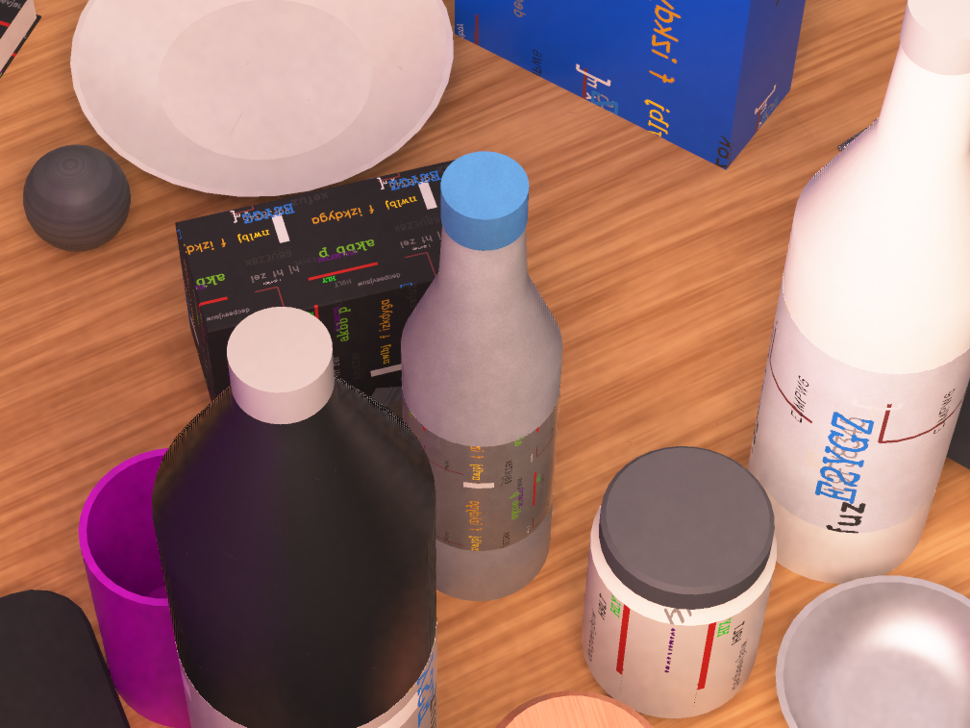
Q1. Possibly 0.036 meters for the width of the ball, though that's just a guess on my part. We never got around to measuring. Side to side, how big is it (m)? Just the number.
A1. 0.047

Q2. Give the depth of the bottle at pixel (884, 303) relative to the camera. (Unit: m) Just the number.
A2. 0.851

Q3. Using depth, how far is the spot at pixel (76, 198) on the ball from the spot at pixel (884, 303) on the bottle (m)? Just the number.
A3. 0.385

